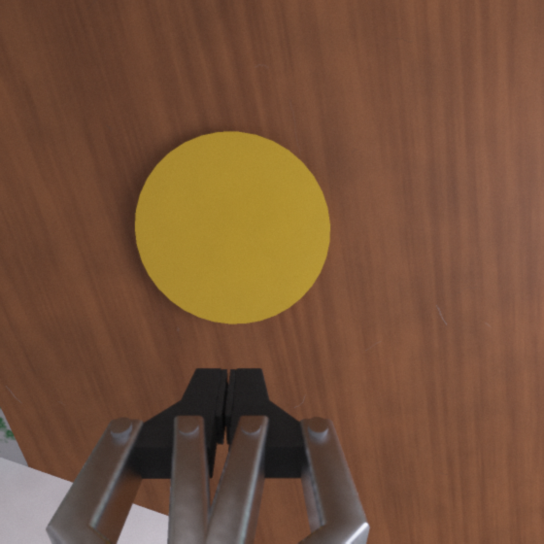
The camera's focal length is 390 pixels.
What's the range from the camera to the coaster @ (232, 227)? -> 200 mm
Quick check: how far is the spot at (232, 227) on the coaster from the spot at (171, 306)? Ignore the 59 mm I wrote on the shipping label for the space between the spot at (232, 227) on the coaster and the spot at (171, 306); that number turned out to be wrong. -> 57 mm
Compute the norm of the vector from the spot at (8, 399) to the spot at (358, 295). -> 215 mm
